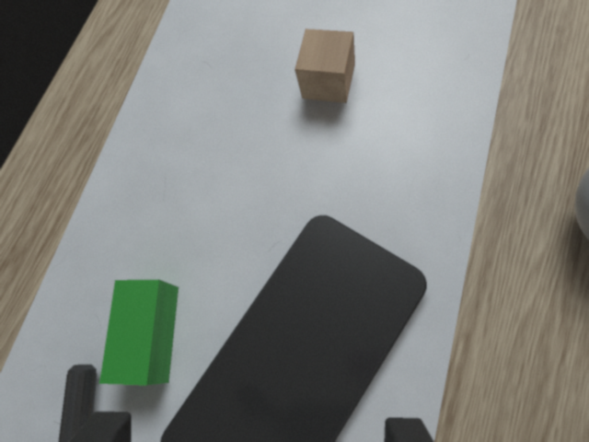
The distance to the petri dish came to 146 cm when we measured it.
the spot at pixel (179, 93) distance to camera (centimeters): 30
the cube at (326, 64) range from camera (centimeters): 25
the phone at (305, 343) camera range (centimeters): 23
